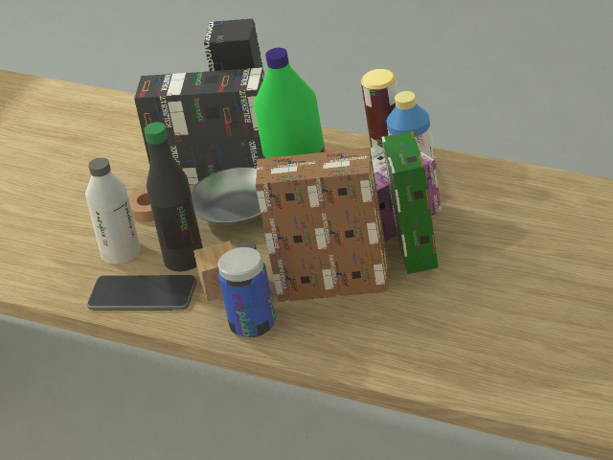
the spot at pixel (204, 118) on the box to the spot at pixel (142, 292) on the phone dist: 30 cm.
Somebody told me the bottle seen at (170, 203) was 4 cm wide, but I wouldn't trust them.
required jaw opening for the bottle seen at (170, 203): 6 cm.
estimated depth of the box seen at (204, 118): 313 cm.
